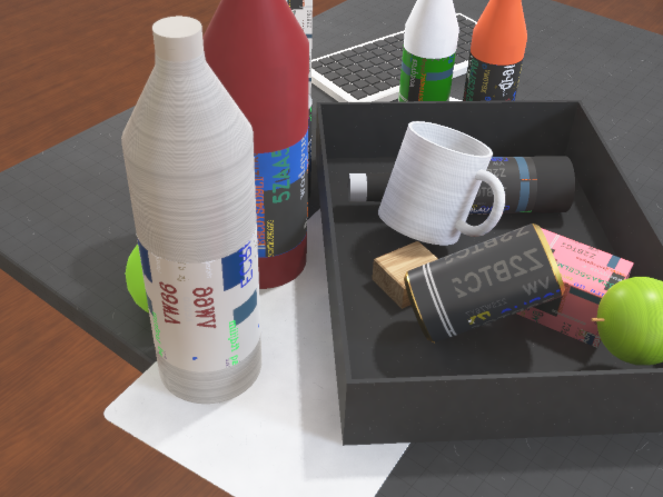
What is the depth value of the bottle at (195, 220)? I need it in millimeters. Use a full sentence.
In camera coordinates, the bottle at (195, 220) has a depth of 545 mm.
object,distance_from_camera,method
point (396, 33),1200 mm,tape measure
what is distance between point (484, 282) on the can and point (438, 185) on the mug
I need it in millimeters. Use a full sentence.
As the crow flies, point (484, 282) on the can to point (438, 185) on the mug is 123 mm.
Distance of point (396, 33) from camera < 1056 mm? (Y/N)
N.
